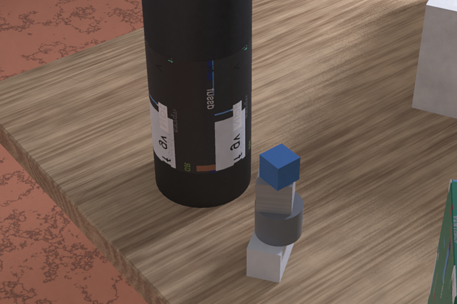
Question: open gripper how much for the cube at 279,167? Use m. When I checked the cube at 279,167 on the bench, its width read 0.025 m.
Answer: 0.025 m

